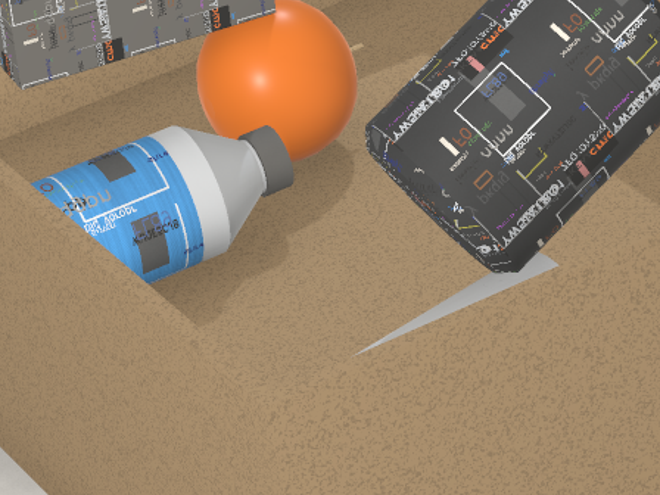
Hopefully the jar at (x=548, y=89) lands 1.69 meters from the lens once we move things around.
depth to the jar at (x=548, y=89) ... 1.54 meters.
